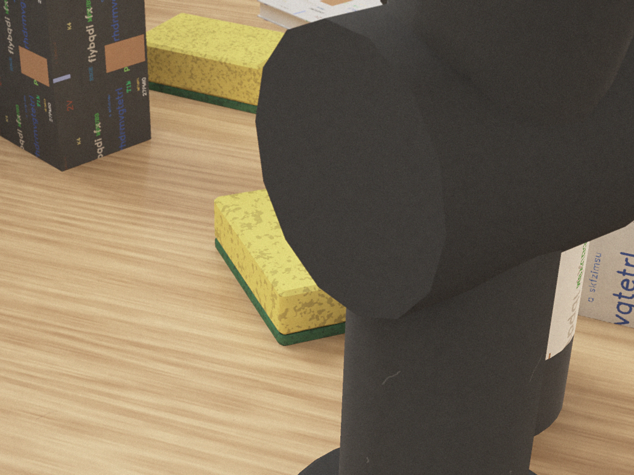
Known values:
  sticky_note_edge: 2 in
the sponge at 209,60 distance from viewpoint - 30.9 in
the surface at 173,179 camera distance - 27.7 in
